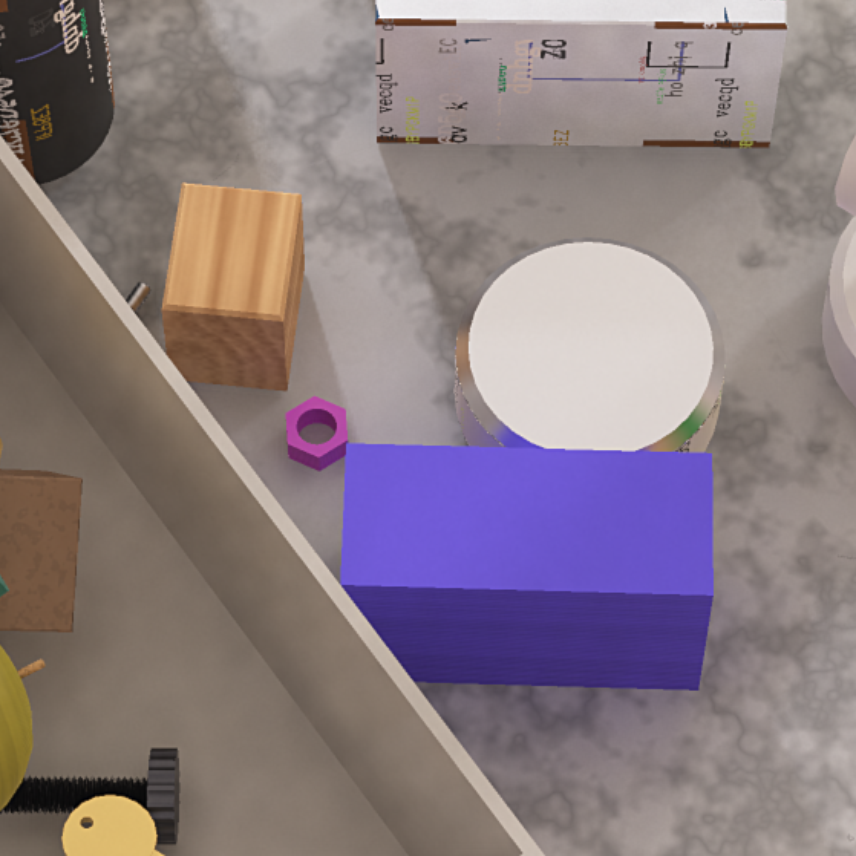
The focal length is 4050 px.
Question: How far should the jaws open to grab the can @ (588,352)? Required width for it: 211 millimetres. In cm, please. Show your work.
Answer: Depth ≈ 127.4 cm
Edge pixels: (457, 340), (723, 347)
Apparent size = √((723 − 457)² + (347 − 340)²) = 266 px
True size = depth × apparent size / focal length = 127.4 × 266 / 4050 = 8.4 cm
